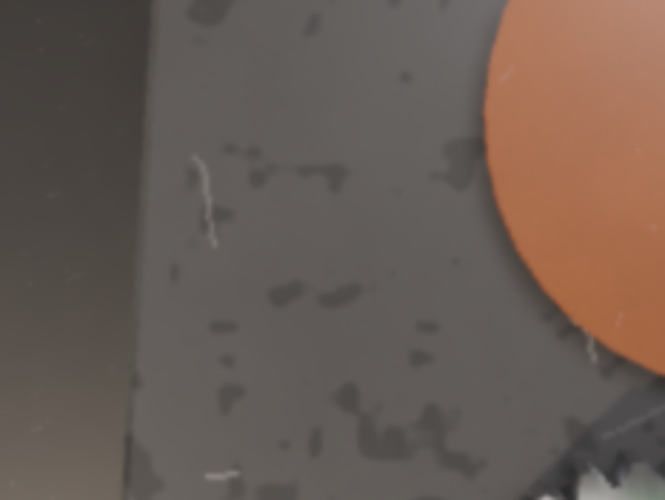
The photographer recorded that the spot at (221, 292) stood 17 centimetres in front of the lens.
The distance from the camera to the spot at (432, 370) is 16.6 centimetres.
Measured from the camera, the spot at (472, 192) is 16.6 centimetres away.
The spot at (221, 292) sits 17 centimetres from the camera.
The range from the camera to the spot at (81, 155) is 77 centimetres.
